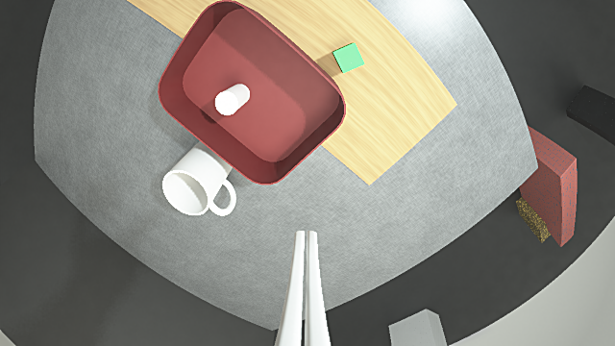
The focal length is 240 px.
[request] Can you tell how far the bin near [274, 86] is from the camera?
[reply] Approximately 30.8 cm.
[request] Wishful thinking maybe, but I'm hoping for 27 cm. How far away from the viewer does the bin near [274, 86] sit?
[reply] Close to 30.8 cm.
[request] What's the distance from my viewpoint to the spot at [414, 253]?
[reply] I'd estimate 48.1 cm.
